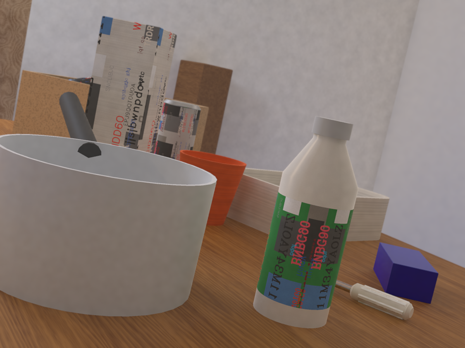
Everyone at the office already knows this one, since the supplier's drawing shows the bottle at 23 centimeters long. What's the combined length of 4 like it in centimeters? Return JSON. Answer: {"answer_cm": 92}
